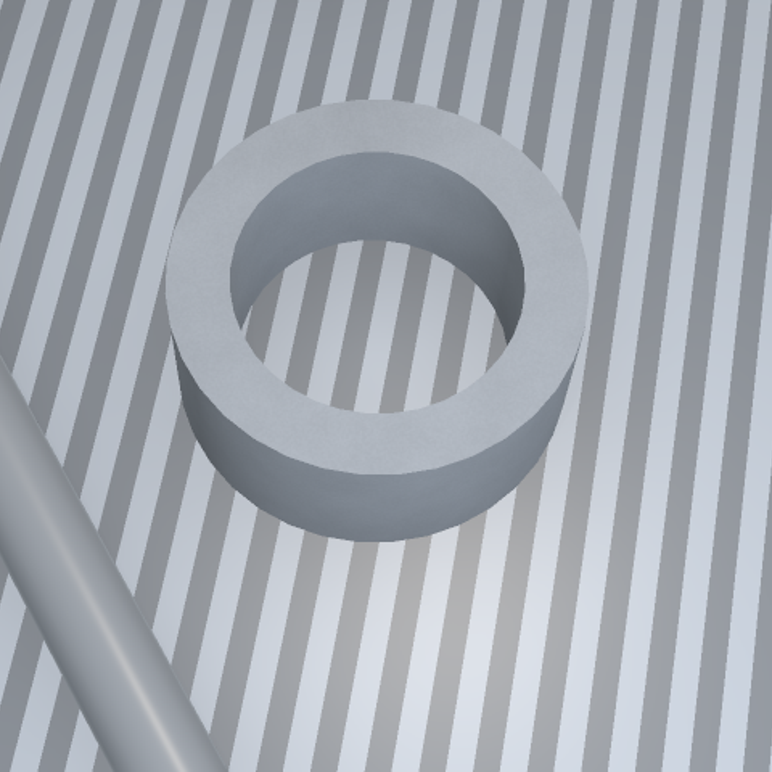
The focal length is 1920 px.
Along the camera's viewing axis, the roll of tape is 20.9 in out.
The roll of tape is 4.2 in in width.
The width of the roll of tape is 4.2 in.
